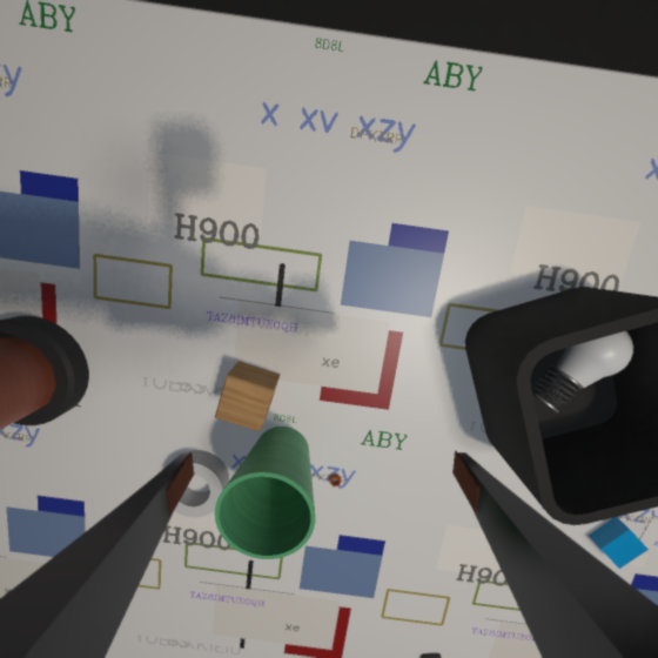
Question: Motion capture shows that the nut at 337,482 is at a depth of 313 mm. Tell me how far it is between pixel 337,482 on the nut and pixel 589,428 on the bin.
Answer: 219 mm

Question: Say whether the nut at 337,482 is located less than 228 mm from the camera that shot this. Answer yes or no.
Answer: no

